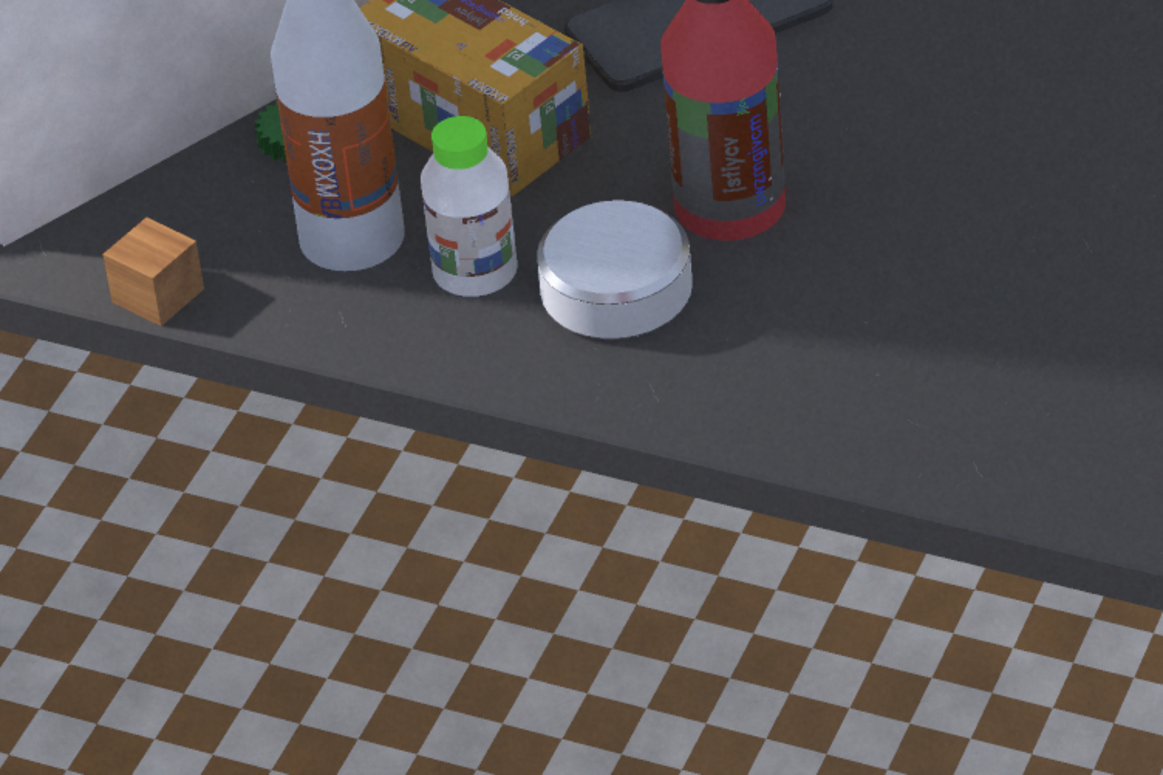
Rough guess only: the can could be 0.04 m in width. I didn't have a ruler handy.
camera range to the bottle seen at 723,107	2.65 m
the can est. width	0.08 m
